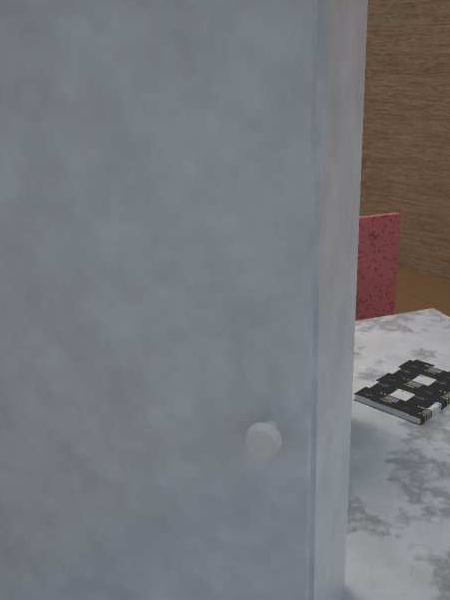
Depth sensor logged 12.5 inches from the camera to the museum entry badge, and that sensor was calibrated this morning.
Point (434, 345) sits 55.7 inches from the camera.
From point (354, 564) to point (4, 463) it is 17.3 inches.
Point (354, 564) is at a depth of 31.8 inches.
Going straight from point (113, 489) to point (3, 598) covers 8.7 inches.
